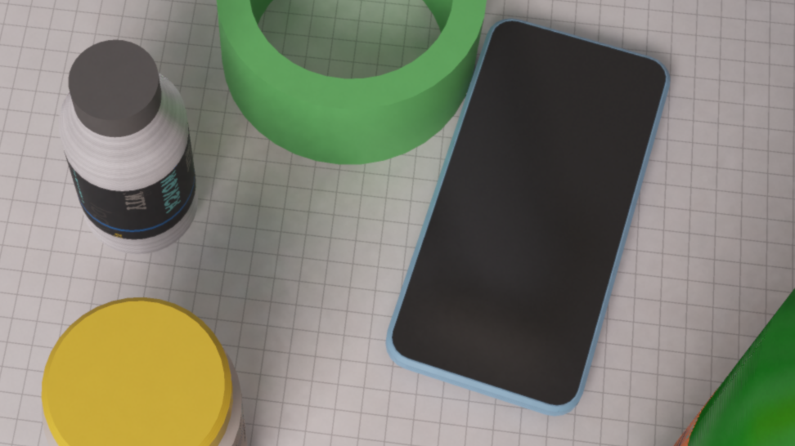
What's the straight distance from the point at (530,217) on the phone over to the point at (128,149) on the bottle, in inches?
6.3 inches

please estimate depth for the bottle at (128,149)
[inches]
22 inches

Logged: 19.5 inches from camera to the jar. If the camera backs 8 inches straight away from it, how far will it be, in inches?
27.5 inches

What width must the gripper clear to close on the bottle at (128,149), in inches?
1.7 inches

